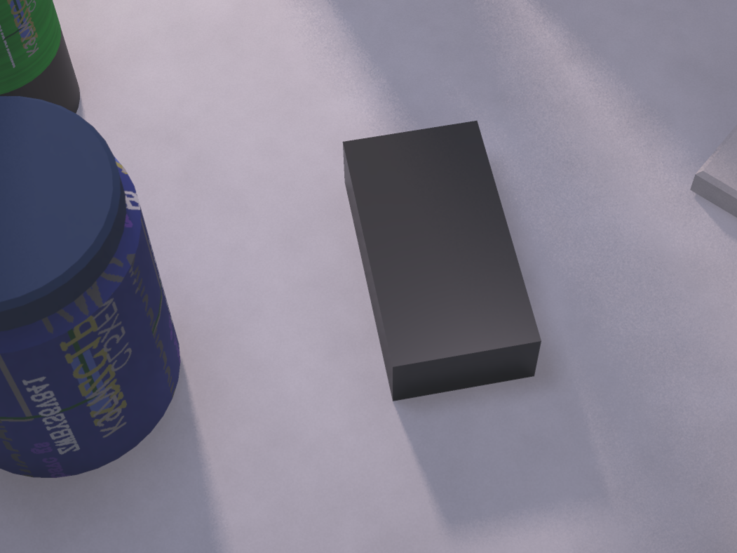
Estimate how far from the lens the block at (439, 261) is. 0.509 m.
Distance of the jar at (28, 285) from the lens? 0.397 m.
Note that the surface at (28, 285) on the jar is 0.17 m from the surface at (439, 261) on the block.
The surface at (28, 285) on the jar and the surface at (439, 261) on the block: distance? 0.17 m.
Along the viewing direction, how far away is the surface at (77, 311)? 0.414 m.
